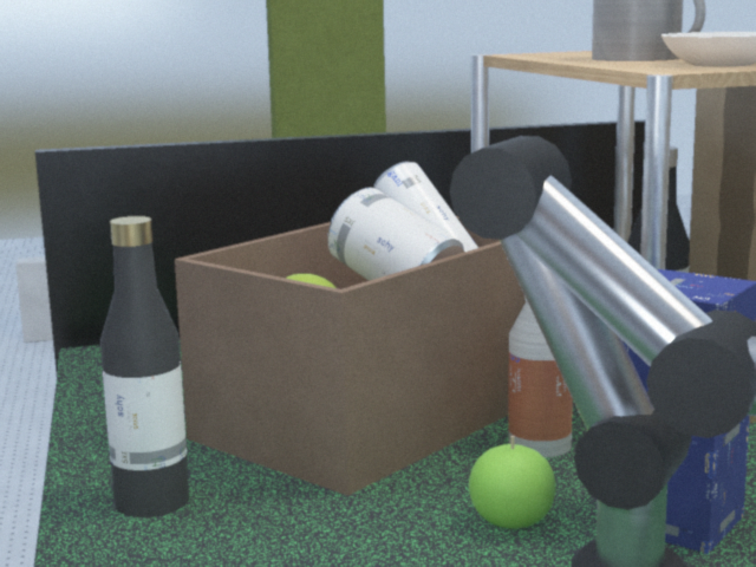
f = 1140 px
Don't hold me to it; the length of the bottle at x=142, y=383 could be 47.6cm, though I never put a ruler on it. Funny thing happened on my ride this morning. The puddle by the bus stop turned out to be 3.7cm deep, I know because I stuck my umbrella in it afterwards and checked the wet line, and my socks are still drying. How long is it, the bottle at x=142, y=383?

23.5cm.

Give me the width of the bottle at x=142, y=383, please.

5.8cm.

